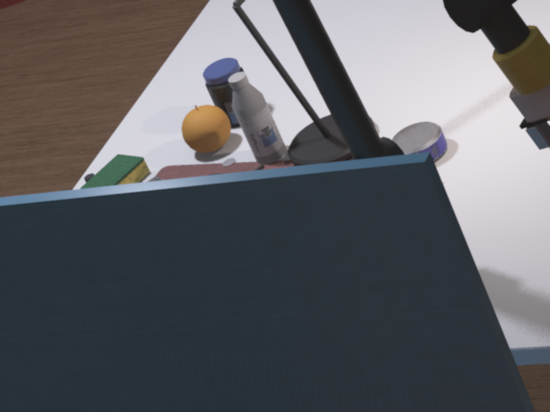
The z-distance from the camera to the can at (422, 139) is 3.66 m.
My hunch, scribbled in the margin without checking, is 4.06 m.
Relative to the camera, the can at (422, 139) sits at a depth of 3.66 m.
